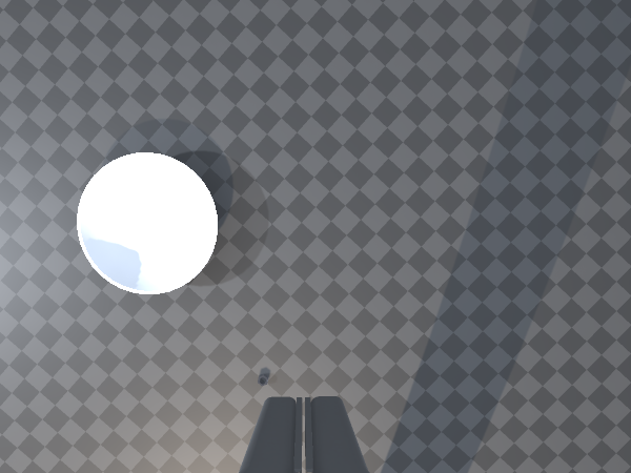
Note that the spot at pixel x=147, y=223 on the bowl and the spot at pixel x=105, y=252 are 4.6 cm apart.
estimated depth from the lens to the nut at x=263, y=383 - 35.9 cm
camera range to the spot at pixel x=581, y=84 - 34.7 cm
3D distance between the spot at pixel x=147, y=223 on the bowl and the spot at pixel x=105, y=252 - 4.6 cm
